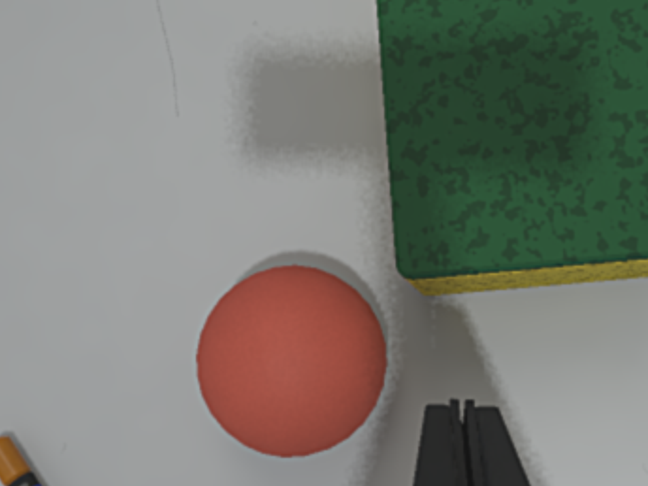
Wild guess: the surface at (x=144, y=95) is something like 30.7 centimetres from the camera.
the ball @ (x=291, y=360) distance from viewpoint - 19.5 centimetres
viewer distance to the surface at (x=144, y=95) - 25.8 centimetres
